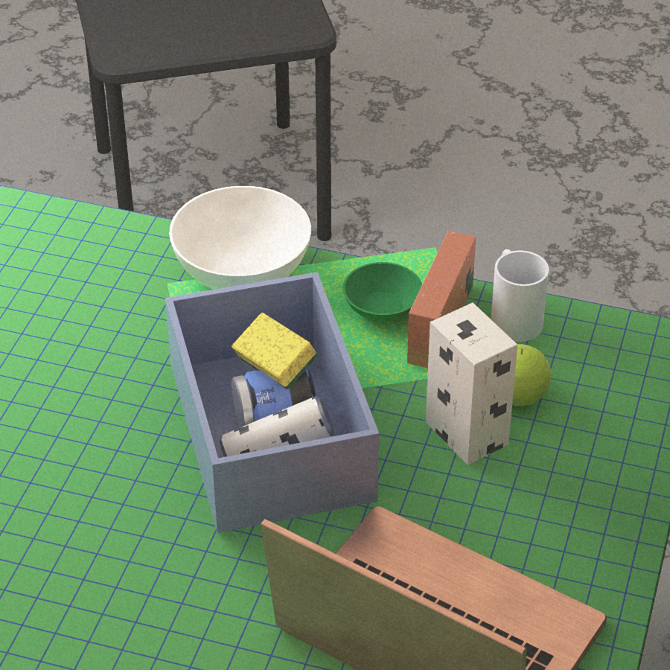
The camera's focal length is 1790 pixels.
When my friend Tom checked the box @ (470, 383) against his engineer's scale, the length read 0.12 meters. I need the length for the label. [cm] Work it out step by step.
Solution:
Real size ≈ 12.0 cm (from the question)
No estimate is needed, so the answer is 12.0 cm.
